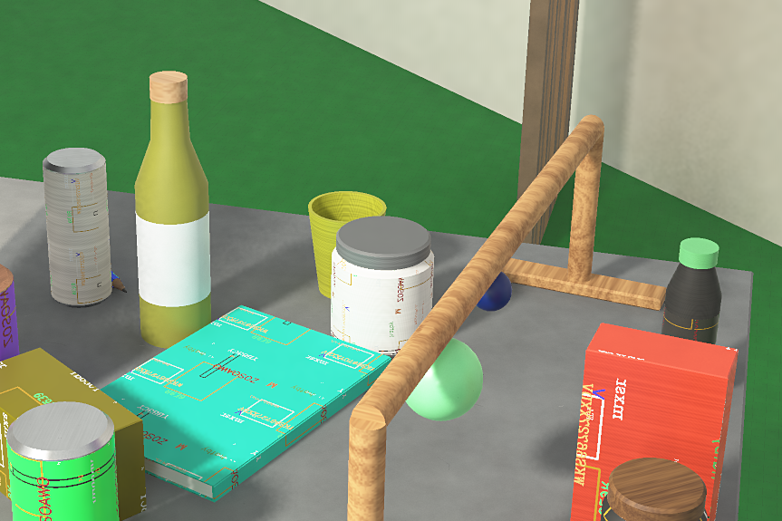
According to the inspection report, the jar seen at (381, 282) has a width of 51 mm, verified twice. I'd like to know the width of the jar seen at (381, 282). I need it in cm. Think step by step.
Actual span = 5.1 cm (as stated)
No estimate is needed, so the answer is 5.1 cm.
